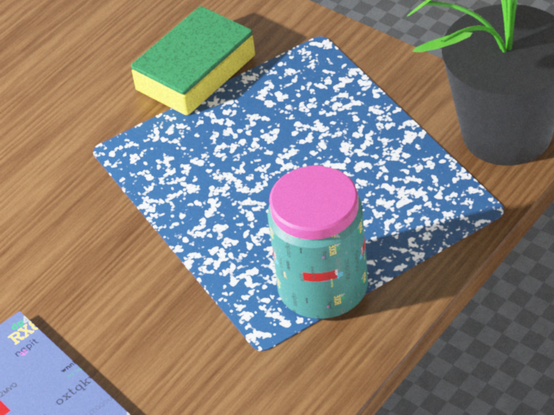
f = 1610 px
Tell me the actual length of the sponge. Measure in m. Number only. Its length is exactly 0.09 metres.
0.09
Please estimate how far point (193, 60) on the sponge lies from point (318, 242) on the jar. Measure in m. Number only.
0.27
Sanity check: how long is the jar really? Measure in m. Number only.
0.11
